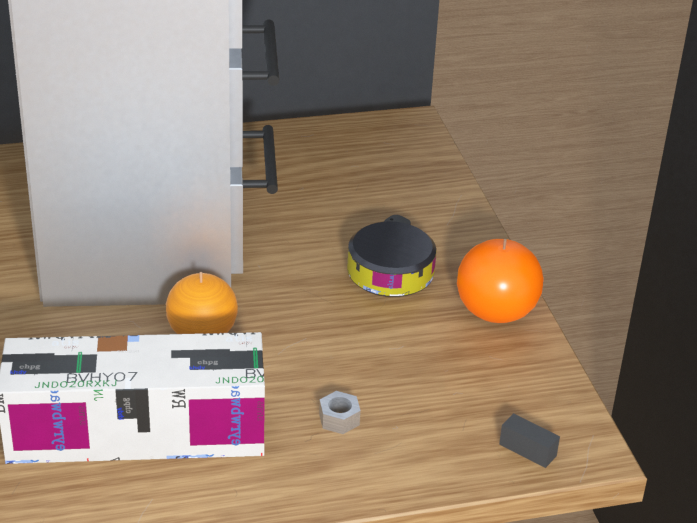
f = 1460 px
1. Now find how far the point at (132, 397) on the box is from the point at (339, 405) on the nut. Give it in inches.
7.5
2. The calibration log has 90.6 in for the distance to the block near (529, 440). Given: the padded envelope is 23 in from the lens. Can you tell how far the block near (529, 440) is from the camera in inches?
90.6
